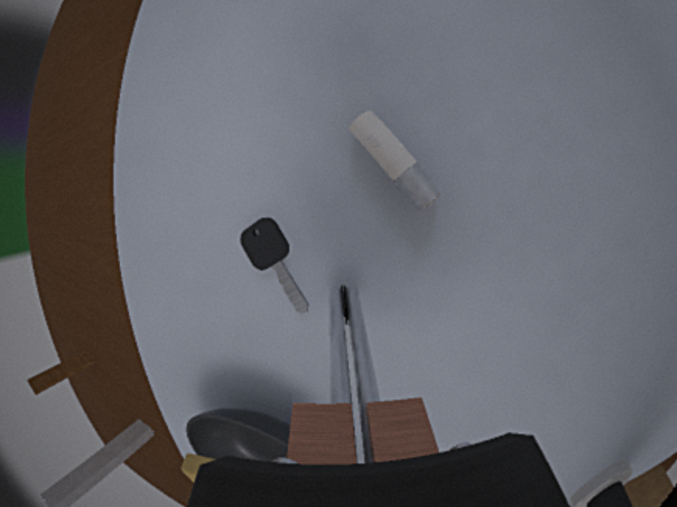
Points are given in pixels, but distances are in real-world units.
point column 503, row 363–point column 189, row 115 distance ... 25 centimetres
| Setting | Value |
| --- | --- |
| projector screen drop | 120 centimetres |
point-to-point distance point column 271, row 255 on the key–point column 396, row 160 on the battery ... 8 centimetres
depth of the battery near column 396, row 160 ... 11 centimetres
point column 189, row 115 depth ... 14 centimetres
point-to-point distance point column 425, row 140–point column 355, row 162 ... 4 centimetres
